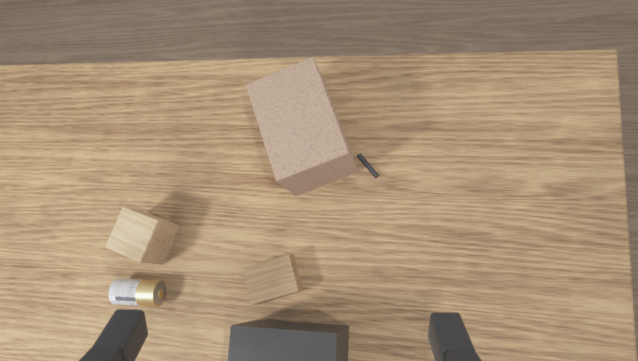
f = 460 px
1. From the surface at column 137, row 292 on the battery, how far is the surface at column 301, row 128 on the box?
23.3 centimeters.
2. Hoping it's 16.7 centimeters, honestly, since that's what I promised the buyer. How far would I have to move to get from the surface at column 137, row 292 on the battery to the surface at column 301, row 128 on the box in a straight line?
23.3 centimeters.
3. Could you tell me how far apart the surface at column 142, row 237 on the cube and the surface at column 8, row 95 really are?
29.9 centimeters.
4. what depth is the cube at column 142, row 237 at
45.3 centimeters.
